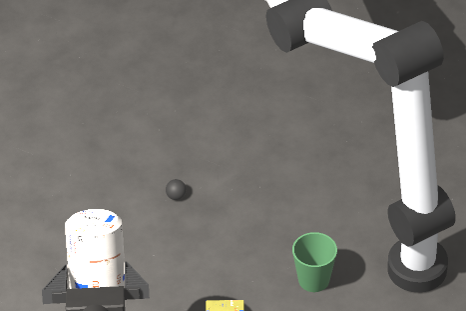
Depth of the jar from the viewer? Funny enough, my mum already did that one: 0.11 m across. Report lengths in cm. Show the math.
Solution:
Actual size ≈ 11.0 cm (your figure)
Opposite edges: (67, 251), (123, 247)
Size in the image = sqrt((123 - 67)^2 + (251 - 247)^2) = 56 px
Focal length ≈ 2270 px
Depth = focal length * actual size / size in the image = 2270 * 11.0 / 56 = 445.9 cm
